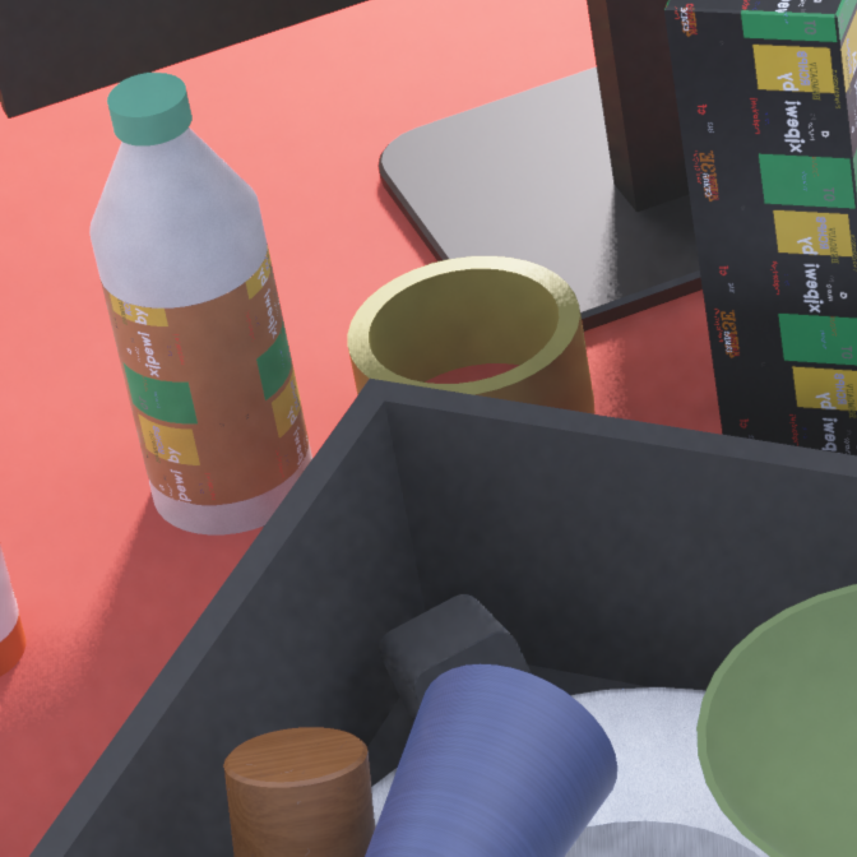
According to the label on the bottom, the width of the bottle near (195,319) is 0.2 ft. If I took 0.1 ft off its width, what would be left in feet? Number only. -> 0.1
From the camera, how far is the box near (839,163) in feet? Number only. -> 4.6
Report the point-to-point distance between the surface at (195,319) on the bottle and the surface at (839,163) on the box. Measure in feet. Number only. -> 0.9
